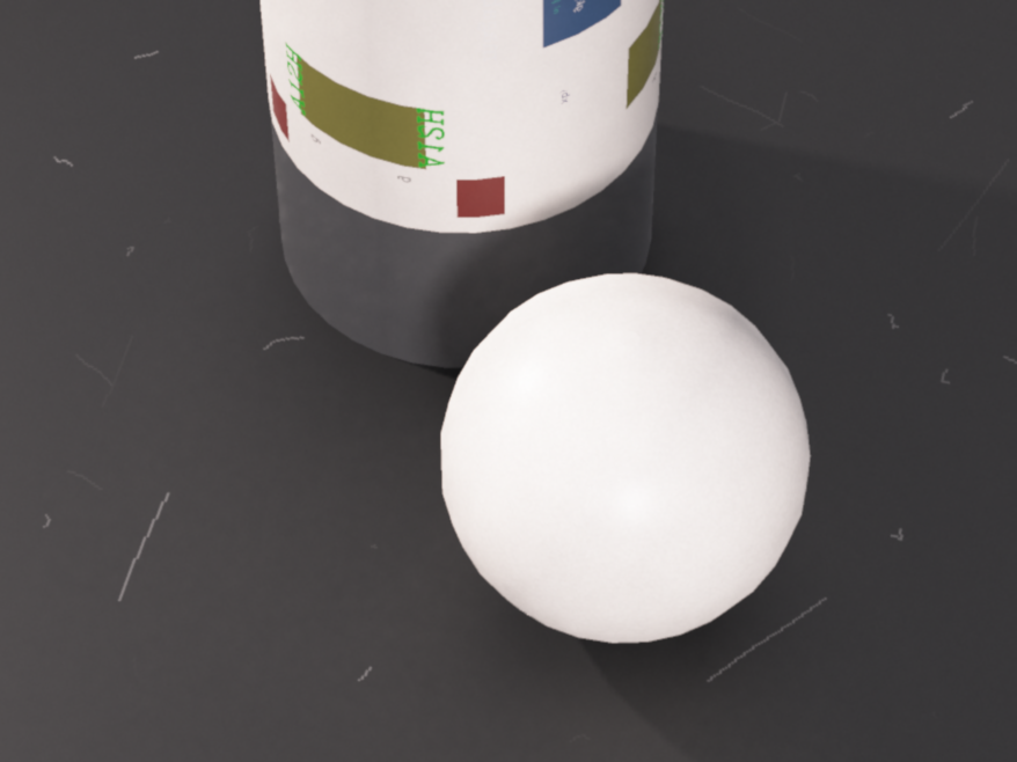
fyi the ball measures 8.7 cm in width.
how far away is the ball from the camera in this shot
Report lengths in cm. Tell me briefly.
76 cm from the camera.
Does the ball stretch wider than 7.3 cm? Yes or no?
Yes
